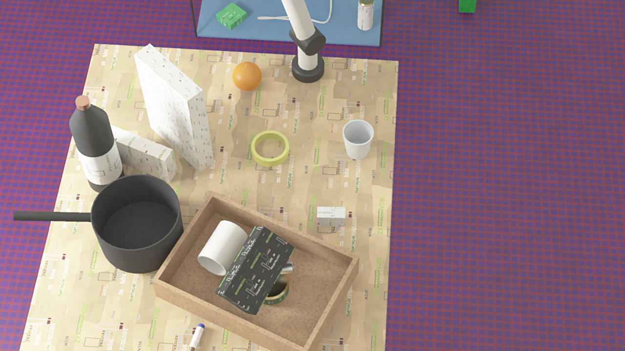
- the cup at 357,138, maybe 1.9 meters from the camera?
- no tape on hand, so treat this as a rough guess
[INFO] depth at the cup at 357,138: 2.63 meters
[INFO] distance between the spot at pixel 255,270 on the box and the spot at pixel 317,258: 0.21 meters
